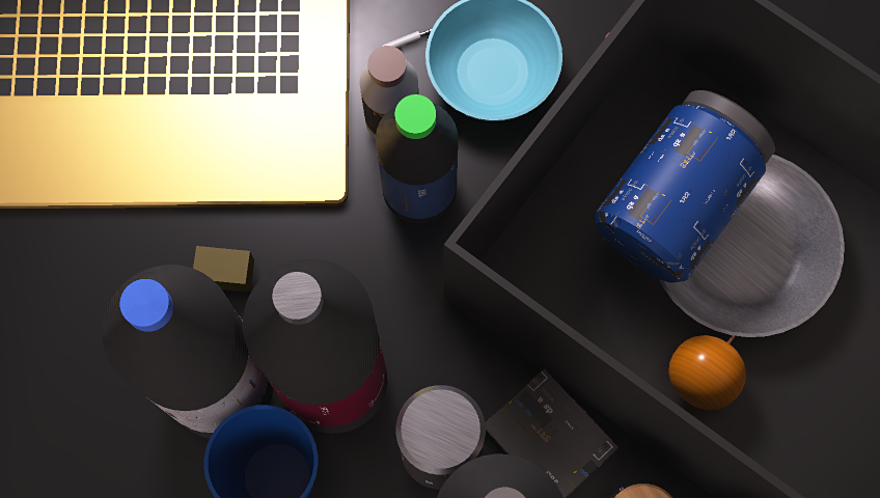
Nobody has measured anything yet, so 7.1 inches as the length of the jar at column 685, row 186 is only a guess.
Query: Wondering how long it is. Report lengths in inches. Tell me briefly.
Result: It measures roughly 5.8 inches.
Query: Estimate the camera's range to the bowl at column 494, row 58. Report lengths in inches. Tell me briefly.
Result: I'd say 49.5 inches.
